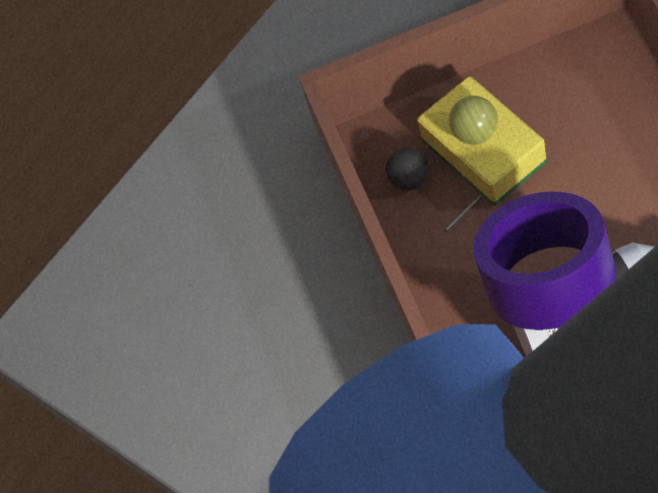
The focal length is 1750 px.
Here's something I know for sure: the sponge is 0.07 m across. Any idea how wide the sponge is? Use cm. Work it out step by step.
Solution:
Actual span = 7.0 cm (your figure)
So the width is 7.0 cm.
